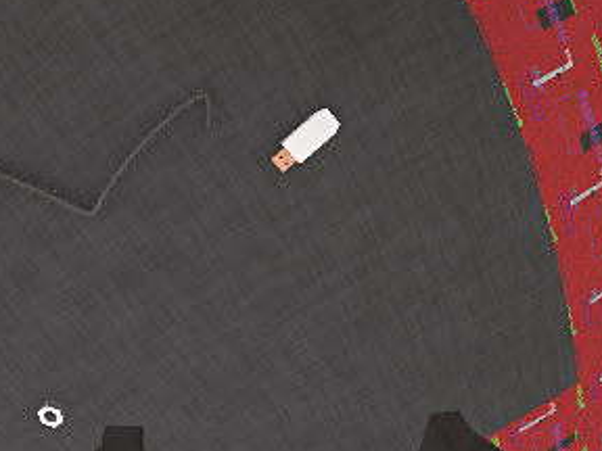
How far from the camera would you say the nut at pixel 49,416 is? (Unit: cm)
35.9 cm.
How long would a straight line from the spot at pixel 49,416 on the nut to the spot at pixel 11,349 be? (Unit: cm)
6.7 cm.
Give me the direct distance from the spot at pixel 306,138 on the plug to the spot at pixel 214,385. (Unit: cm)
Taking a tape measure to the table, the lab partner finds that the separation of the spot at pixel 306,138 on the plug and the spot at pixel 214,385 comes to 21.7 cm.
21.7 cm.
